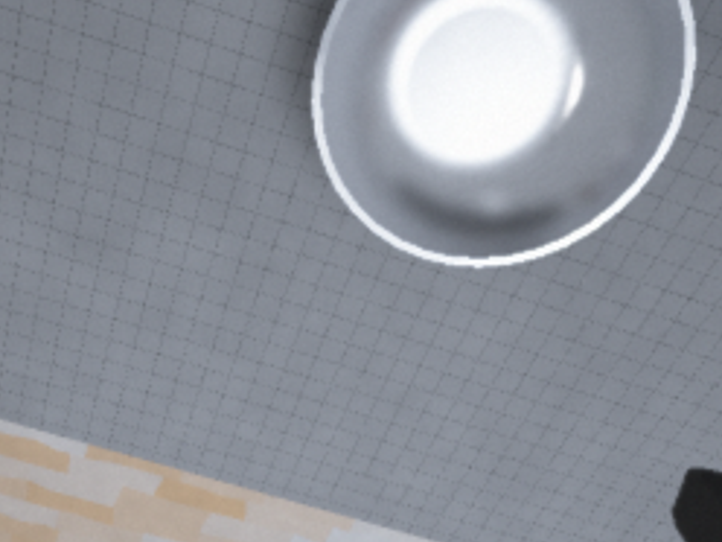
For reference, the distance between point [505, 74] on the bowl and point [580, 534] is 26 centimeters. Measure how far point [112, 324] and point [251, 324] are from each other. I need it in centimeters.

6.9 centimeters

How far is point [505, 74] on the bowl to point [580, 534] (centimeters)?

I get 26 centimeters.

